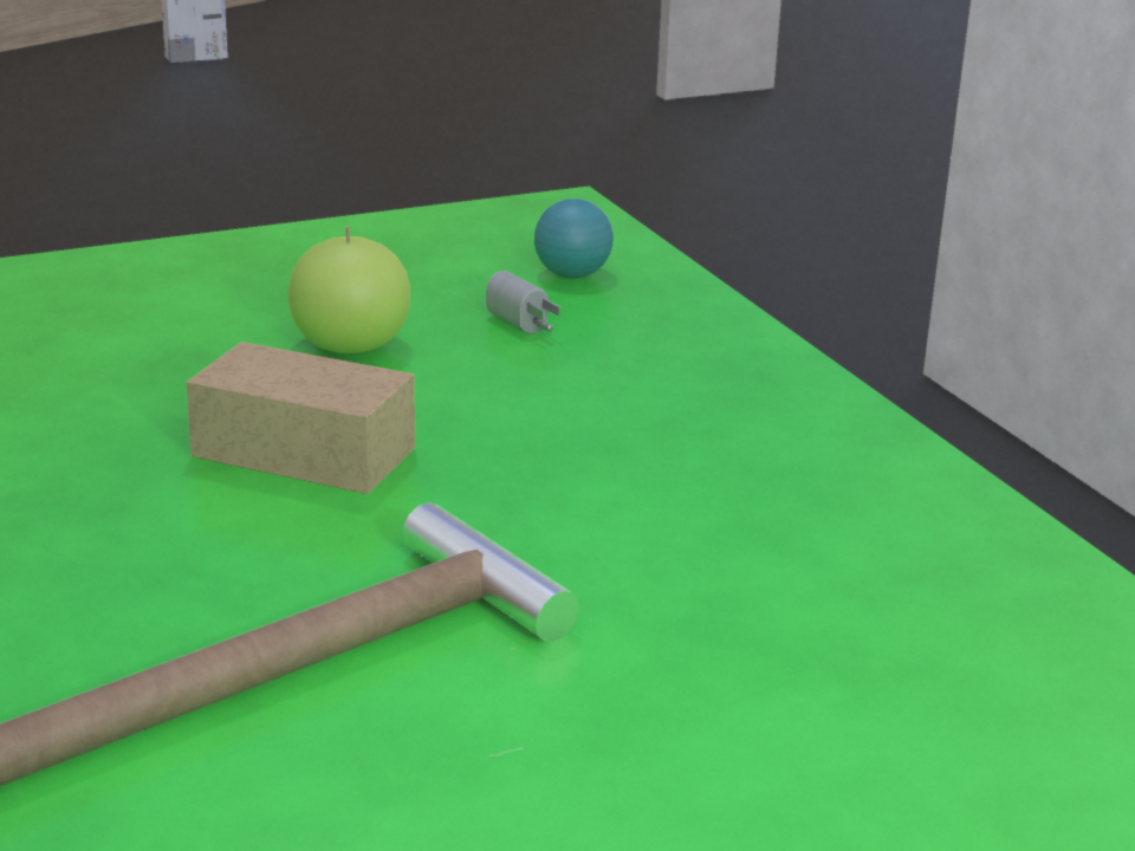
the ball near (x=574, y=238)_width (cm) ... 5.5
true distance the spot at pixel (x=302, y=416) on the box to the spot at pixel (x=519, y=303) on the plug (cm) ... 24.5
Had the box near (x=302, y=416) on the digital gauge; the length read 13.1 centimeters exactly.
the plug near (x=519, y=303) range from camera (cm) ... 121.8
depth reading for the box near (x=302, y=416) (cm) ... 102
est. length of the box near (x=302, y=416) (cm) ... 13.1
